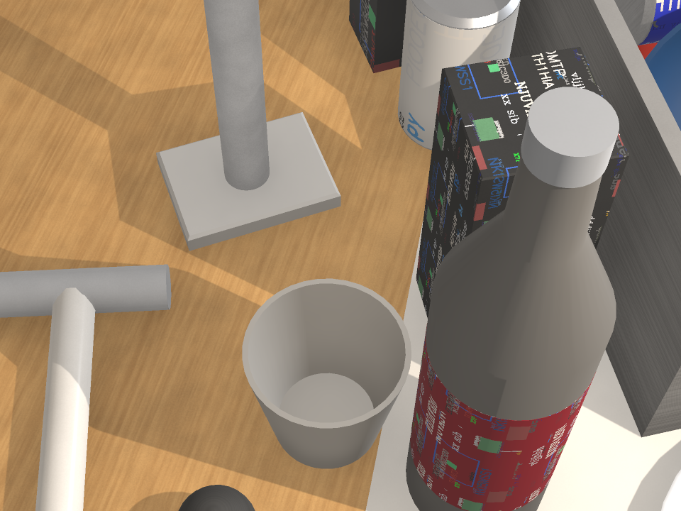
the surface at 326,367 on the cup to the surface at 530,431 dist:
18 centimetres
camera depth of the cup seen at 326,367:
66 centimetres
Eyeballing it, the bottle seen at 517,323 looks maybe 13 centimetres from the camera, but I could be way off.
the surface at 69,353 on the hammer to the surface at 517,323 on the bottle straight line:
30 centimetres
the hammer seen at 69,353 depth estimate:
65 centimetres
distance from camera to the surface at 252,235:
72 centimetres
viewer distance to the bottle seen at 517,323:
45 centimetres
